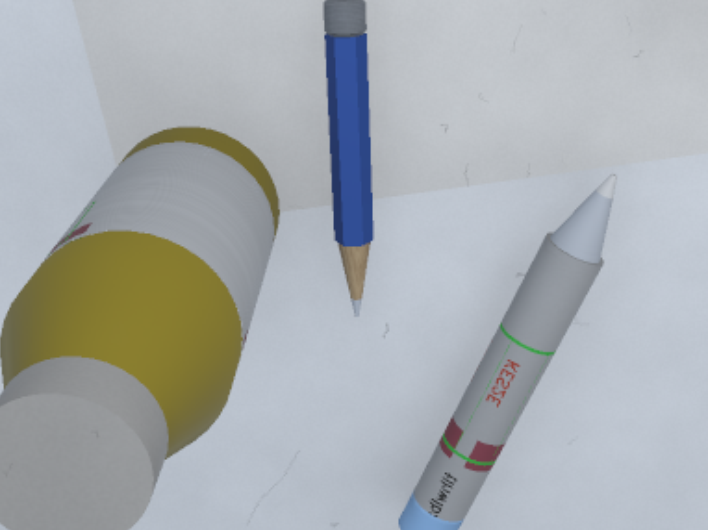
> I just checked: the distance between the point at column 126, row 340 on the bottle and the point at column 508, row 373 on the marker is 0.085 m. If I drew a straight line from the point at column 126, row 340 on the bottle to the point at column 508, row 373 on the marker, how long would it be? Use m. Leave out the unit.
0.085
